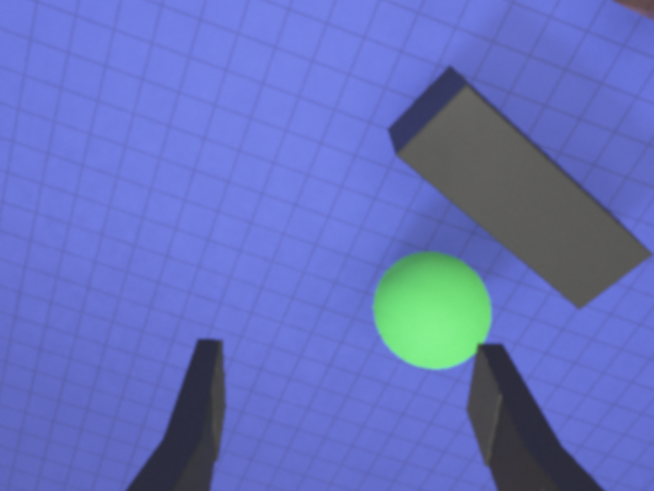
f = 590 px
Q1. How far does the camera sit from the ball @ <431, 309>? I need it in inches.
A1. 7.6 inches.

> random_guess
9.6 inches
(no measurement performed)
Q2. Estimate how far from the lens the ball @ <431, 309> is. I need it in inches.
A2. 7.6 inches.

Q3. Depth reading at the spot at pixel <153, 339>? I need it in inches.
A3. 9.6 inches.

